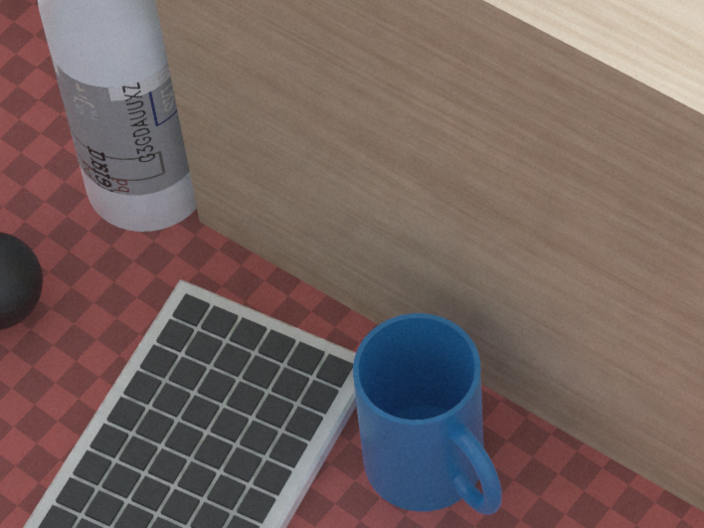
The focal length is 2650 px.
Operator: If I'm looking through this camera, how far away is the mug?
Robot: The distance between the lens and the mug is 1.51 m.
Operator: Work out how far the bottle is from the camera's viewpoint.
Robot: Along the camera's viewing axis, the bottle is 1.45 m out.
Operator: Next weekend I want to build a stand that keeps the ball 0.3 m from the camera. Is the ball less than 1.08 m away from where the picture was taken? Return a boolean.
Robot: False
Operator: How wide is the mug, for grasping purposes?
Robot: Width-wise, the mug comes in at 0.07 m.
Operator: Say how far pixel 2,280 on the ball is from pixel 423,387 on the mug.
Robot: Between pixel 2,280 on the ball and pixel 423,387 on the mug, the distance is 0.25 m.
